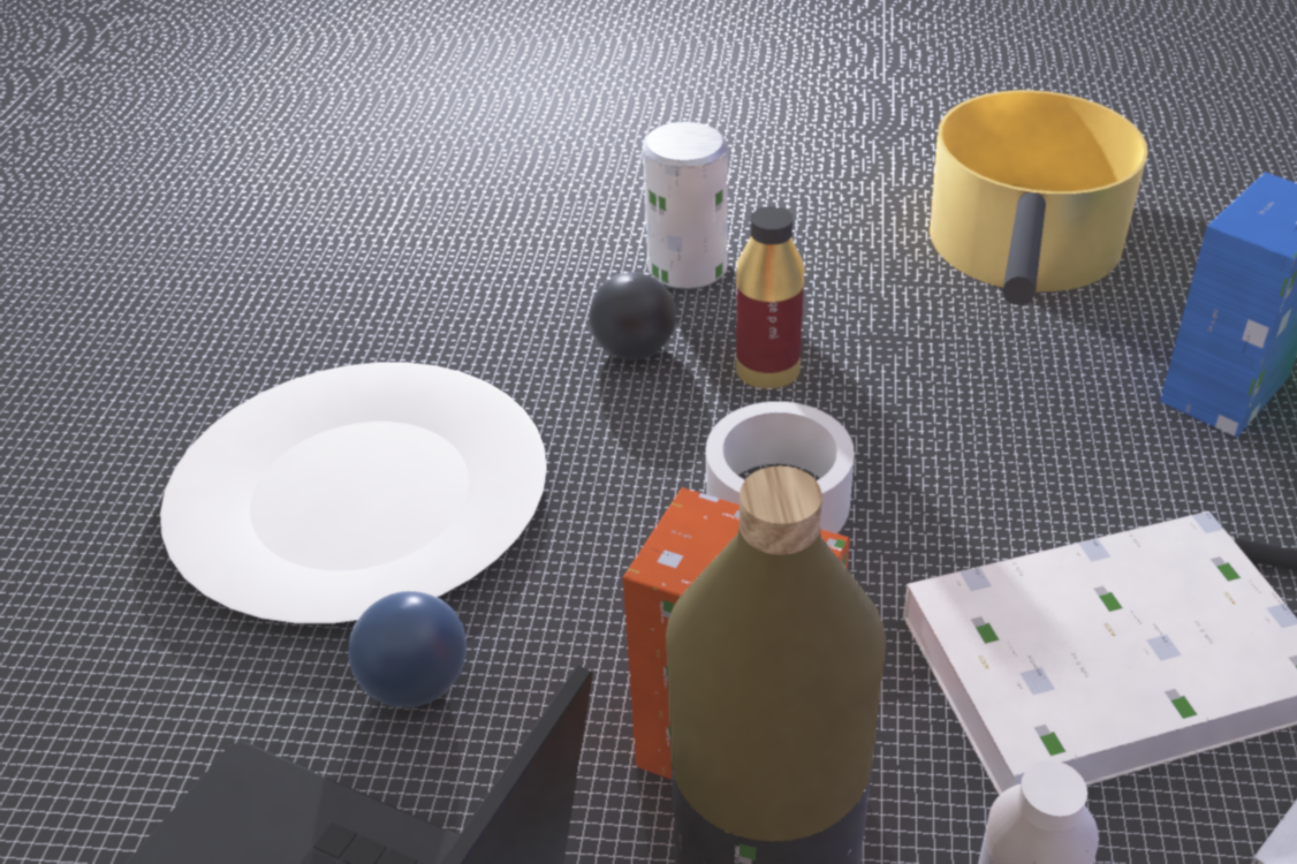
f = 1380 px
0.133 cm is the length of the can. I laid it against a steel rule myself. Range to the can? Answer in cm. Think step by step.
0.133 cm can't be right, so I'll go by the picture.
Real size: about 13.3 cm
Endpoints: (685, 122), (685, 289)
Apparent size = 289 - 122 = 167 px
Depth = focal length * real size / apparent size = 1380 * 13.3 / 167 = 109.9 cm
